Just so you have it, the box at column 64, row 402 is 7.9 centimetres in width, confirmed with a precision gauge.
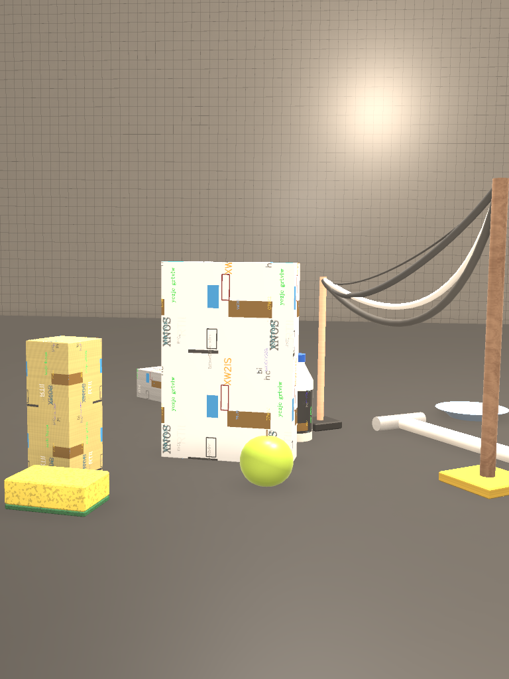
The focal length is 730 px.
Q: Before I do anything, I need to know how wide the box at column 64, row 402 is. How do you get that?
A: Physical size = 7.9 cm (given)
There's nothing to calculate: the width is 7.9 cm.
